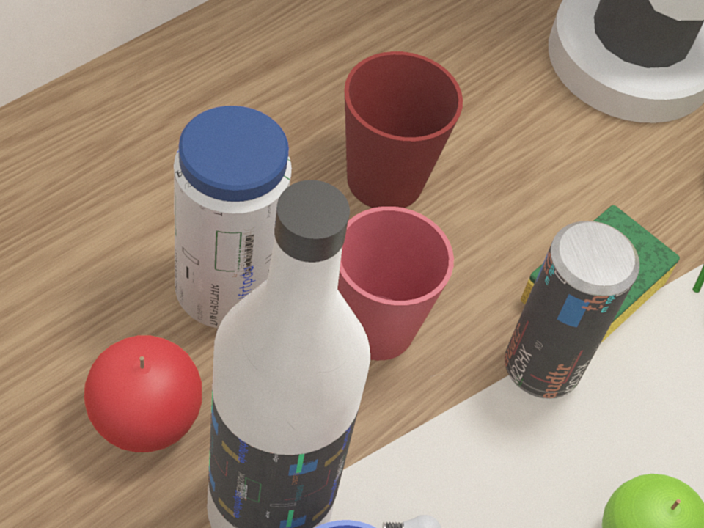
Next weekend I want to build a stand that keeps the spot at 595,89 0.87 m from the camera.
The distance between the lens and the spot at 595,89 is 0.947 m.
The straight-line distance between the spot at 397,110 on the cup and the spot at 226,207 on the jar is 0.224 m.
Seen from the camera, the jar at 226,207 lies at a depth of 0.7 m.
